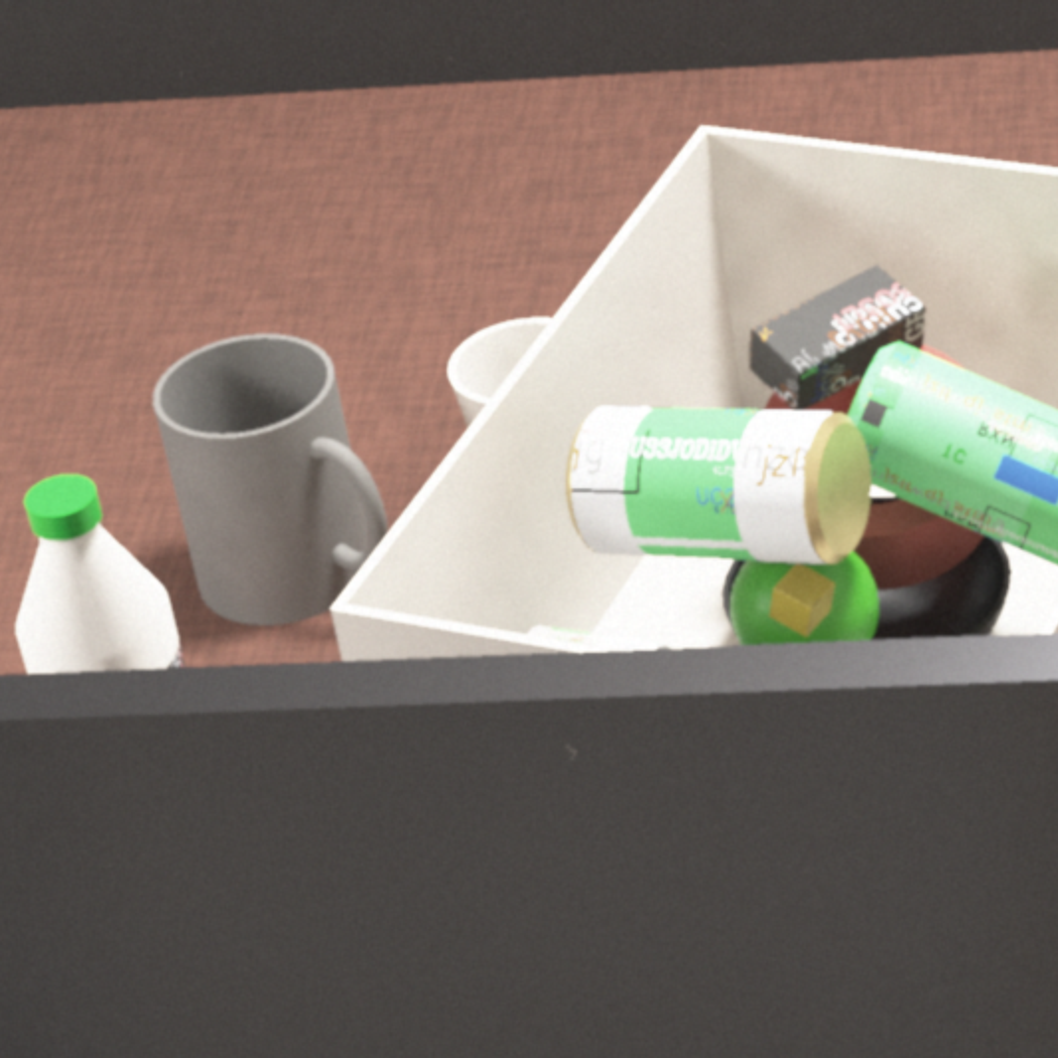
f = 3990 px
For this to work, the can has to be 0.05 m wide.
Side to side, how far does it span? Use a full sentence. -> The width of the can is 0.06 m.
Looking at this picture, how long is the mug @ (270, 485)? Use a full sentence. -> The true length of the mug @ (270, 485), not its pixel size, is 0.14 m.
